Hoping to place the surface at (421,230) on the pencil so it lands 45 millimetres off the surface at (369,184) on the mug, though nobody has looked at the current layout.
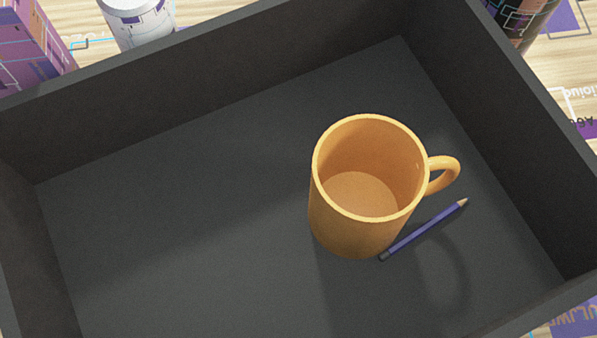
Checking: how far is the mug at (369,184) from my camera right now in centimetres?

It's roughly 49.4 cm from the lens.

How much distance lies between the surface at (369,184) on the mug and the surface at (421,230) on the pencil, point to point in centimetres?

Somewhere around 6.1 cm.

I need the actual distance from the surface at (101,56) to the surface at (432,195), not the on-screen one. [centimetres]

Close to 35 cm.

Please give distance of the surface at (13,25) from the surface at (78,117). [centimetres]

Approximately 8.6 cm.

